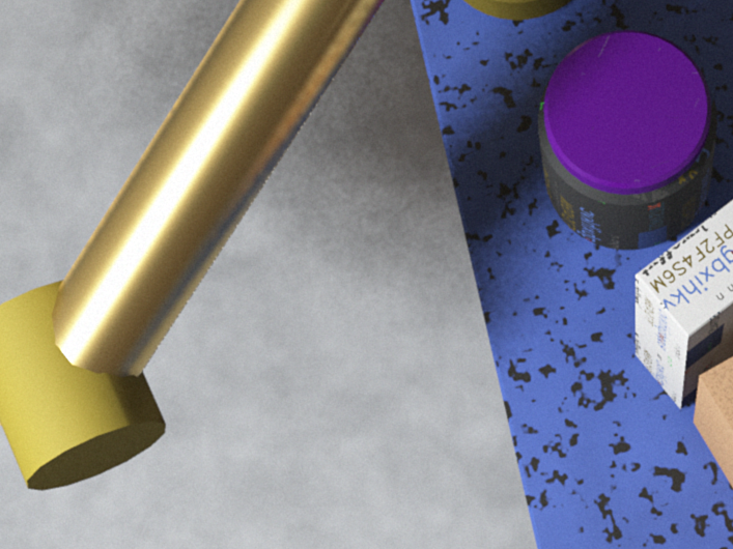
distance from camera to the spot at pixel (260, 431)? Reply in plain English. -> It's roughly 2020 millimeters from the lens.
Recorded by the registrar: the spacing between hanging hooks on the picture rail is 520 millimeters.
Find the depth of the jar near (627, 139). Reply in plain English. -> 1155 millimeters from the camera.
